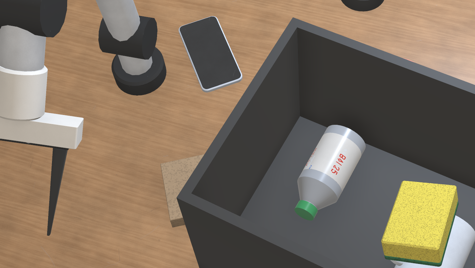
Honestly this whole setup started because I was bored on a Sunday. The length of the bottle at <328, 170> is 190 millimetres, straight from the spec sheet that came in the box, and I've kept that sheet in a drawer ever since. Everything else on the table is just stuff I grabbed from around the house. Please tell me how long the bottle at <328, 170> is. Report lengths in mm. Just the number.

190

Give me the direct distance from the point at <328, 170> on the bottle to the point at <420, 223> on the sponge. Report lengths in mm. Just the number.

228

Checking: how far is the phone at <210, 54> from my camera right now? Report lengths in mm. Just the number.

1732

